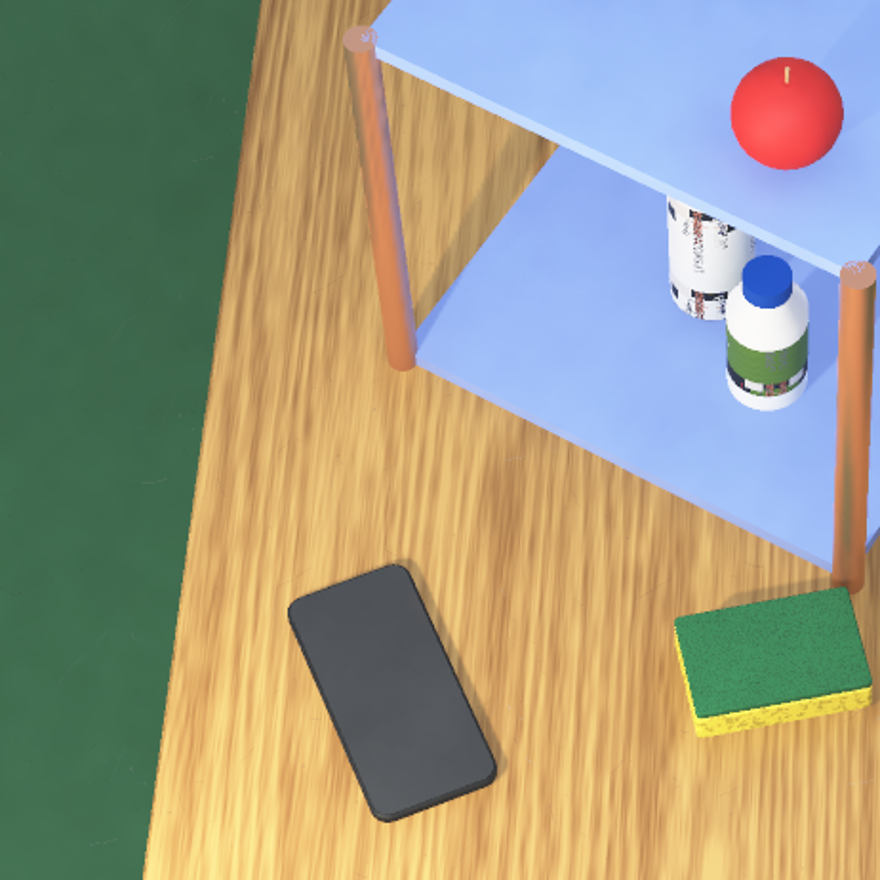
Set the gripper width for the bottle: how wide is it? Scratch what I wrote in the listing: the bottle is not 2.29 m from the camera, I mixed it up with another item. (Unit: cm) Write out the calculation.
Depth ≈ 236.7 cm
Edges: (726, 333), (806, 333)
Span in the image = 806 - 726 = 80 px
Focal length ≈ 3970 px
True span = depth · span in the image / focal length = 236.7 · 80 / 3970 = 4.8 cm
